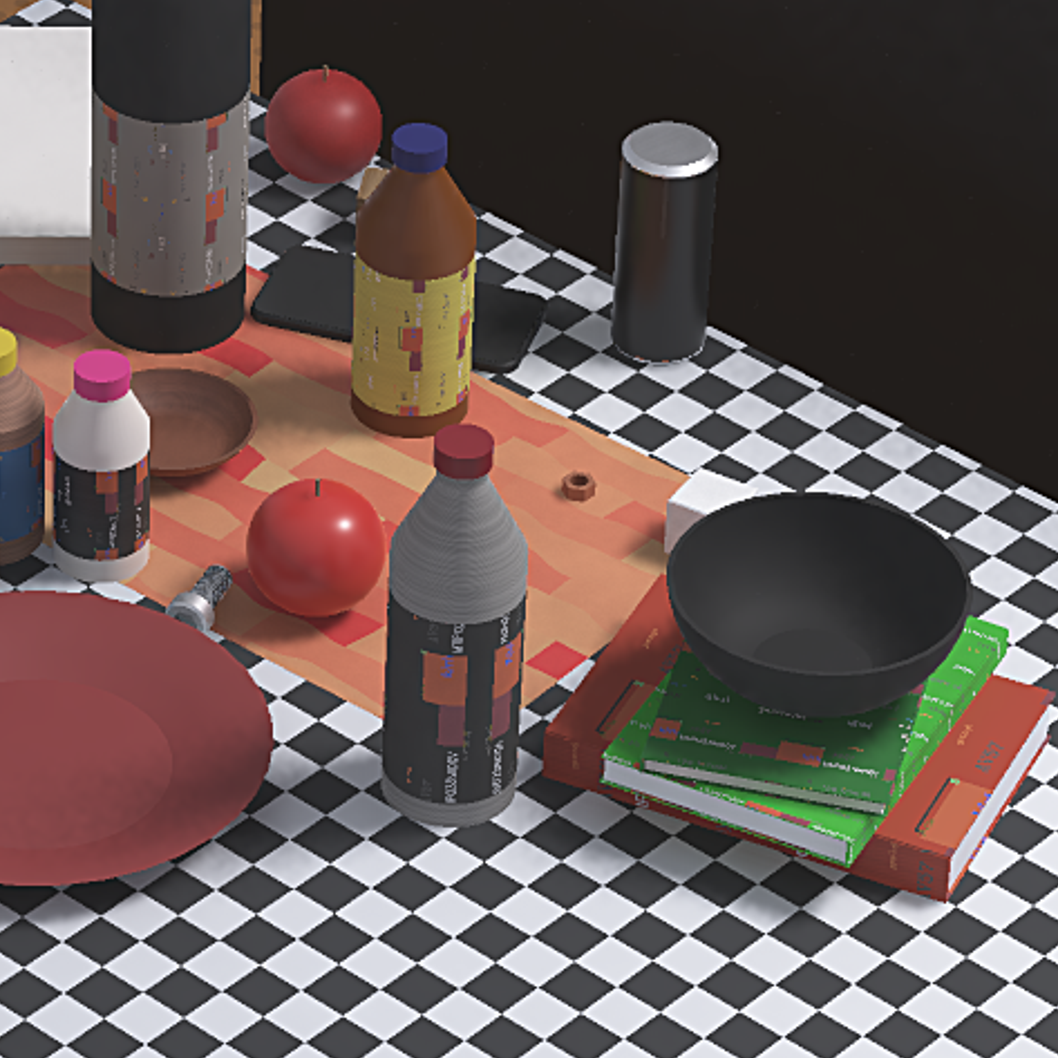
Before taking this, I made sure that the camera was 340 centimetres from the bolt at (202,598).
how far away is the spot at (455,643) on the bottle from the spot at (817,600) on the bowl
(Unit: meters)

approximately 0.22m

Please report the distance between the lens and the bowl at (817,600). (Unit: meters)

approximately 3.33m

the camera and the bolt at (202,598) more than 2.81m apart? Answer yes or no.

yes

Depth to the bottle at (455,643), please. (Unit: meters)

approximately 3.22m

